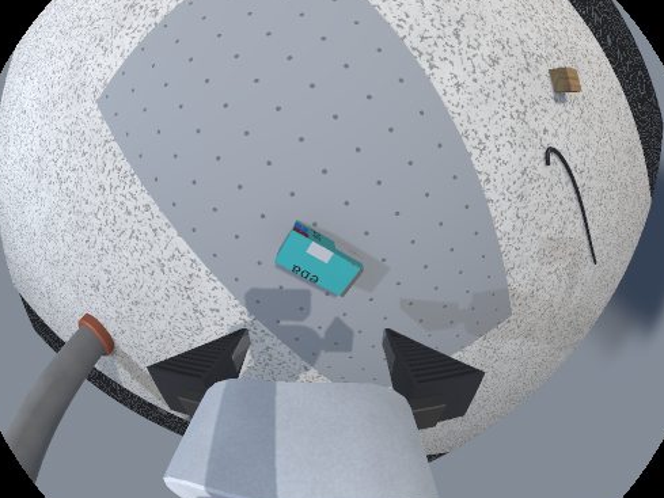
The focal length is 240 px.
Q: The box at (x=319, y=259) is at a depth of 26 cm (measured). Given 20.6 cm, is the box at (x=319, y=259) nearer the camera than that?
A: no
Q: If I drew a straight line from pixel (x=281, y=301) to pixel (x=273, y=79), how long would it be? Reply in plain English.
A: It comes to 29.2 cm.
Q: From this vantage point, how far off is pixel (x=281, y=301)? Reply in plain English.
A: 32.9 cm from the camera.
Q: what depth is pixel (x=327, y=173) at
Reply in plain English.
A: It's 26 cm away.
